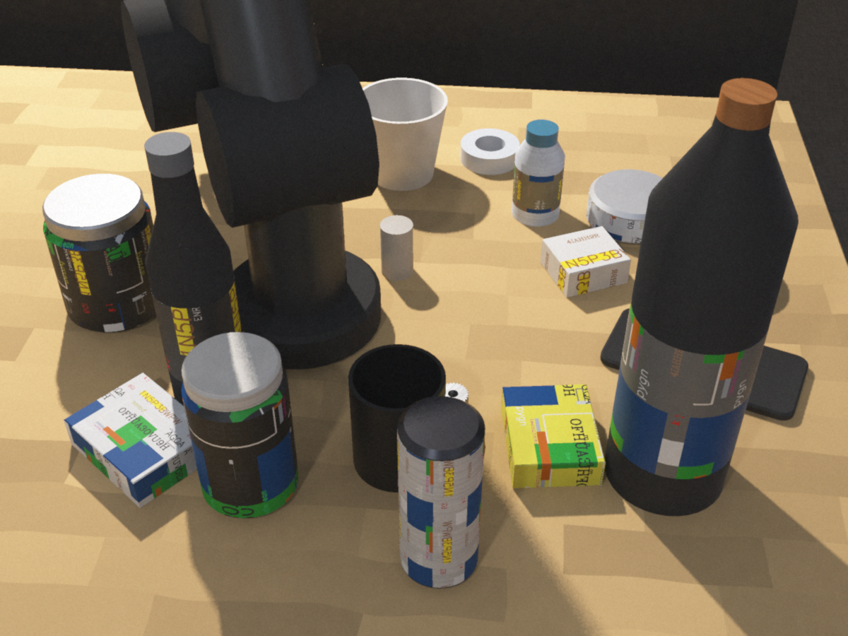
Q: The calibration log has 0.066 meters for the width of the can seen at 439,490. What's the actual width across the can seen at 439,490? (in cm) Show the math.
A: Physical size = 6.6 cm (as stated)
So the width is 6.6 cm.
